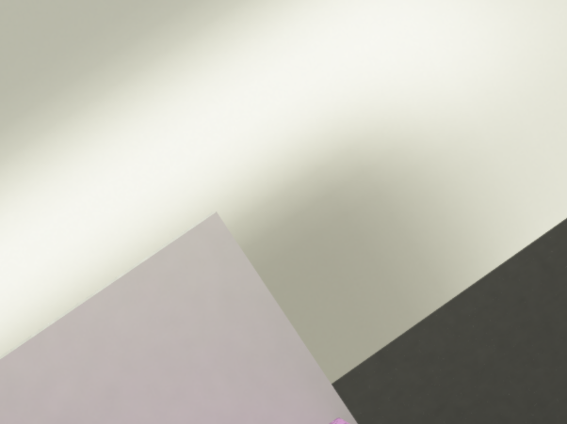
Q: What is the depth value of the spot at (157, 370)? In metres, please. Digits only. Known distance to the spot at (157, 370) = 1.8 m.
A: 1.8
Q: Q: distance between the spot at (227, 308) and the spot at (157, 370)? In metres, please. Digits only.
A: 0.1
